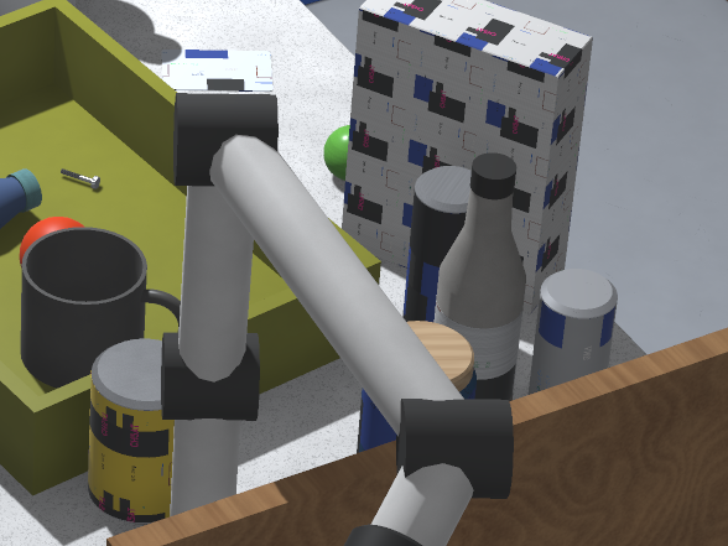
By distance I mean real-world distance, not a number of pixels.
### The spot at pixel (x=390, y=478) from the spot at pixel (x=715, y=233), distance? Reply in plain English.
About 7 ft apart.

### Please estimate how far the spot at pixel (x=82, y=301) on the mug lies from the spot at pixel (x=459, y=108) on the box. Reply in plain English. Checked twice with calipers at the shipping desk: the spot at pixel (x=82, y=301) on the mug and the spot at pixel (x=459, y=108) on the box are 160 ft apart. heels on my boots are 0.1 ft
It looks closer to 1 ft, so I'd double-check that 160 ft.

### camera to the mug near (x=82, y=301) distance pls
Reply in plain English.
The depth is 10 ft.

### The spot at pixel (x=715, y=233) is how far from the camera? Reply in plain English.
Roughly 15 ft.

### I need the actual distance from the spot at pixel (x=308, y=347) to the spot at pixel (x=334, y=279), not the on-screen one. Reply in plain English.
Estimated: 2 ft.

